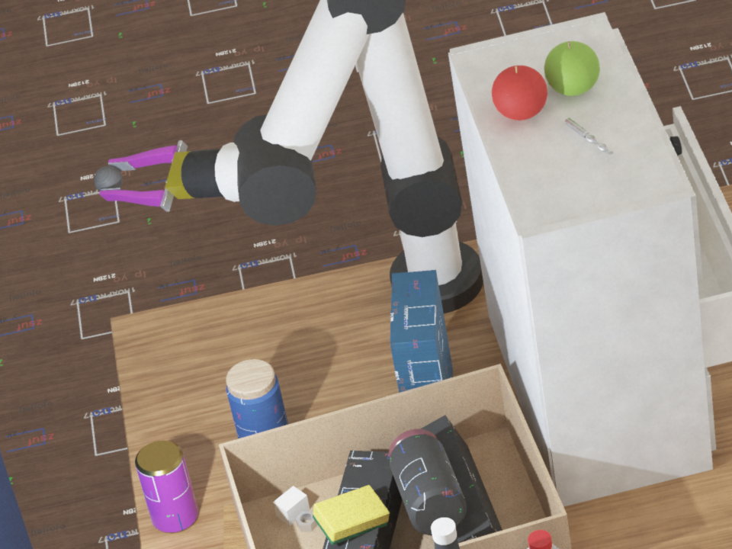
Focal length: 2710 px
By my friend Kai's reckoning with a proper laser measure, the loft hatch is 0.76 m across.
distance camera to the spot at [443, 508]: 3.48 m
